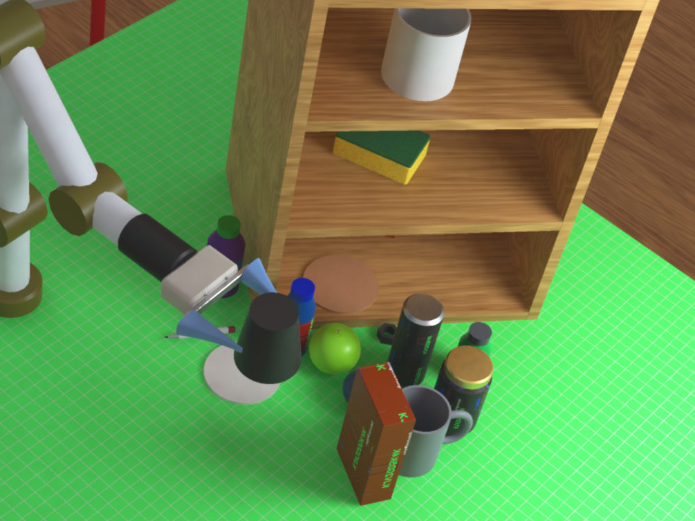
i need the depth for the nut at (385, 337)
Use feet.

6.7 ft

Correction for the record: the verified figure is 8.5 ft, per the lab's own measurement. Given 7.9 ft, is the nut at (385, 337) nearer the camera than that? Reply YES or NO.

NO

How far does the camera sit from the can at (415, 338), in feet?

8 ft

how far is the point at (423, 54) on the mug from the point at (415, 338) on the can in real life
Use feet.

1.6 ft

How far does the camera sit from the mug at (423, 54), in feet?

7.4 ft

